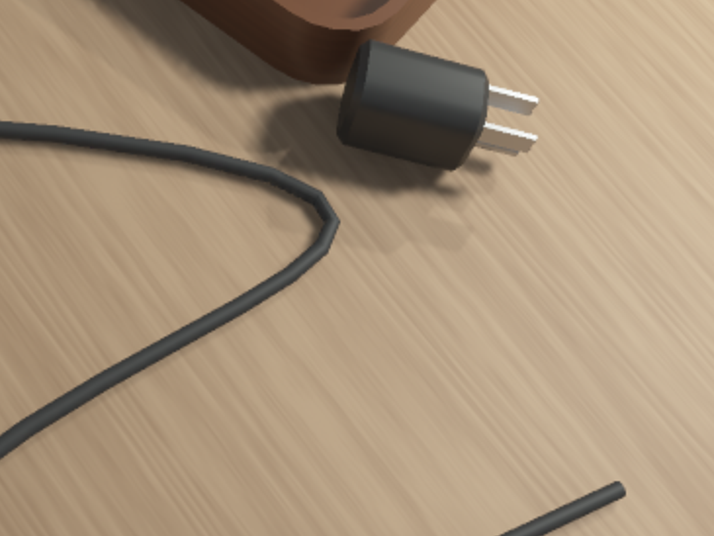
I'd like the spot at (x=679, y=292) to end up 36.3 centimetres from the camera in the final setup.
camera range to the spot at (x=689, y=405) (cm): 27.1
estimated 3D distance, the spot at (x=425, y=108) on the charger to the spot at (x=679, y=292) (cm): 9.2
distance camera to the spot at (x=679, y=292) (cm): 28.8
